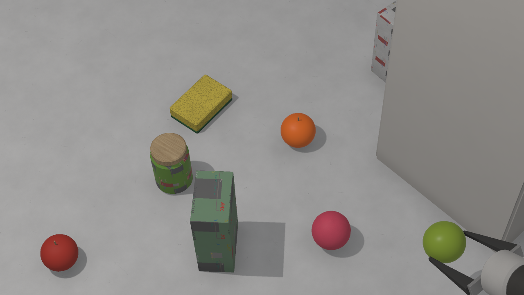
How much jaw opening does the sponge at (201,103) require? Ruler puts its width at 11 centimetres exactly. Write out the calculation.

True size ≈ 11.0 cm (as stated)
So the width is 11.0 cm.
